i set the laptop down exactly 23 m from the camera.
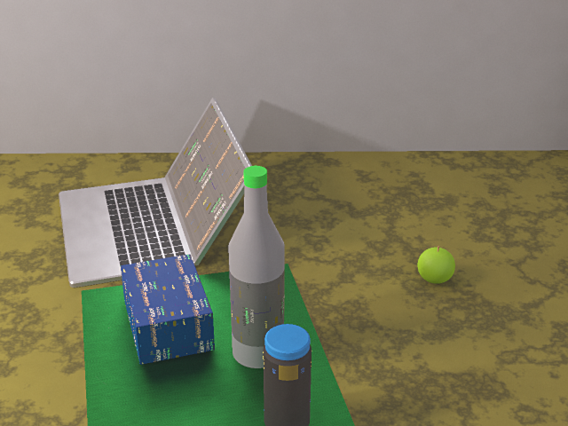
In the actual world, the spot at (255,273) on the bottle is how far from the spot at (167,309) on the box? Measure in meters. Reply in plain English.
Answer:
approx 0.167 m
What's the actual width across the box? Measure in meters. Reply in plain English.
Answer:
Probably around 0.117 m.
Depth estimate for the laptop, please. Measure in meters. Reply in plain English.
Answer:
I think there's been a mix-up: it looks like 1.569 m, not 23 m.
